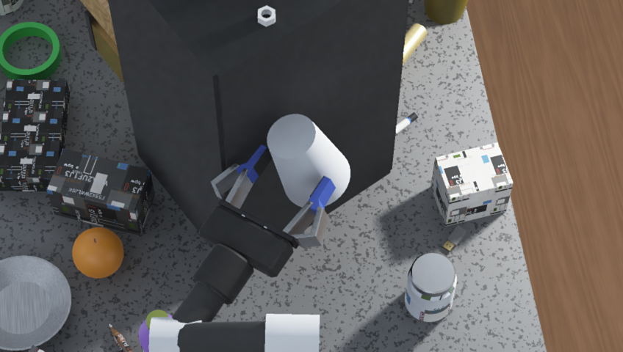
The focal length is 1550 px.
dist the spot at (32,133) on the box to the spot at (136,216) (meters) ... 0.22
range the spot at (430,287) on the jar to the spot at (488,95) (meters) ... 1.41
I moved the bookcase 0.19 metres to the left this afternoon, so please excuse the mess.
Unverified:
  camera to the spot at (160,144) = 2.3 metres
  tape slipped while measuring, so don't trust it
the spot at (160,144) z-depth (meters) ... 2.11
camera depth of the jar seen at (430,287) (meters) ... 2.06
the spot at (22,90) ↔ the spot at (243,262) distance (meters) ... 0.62
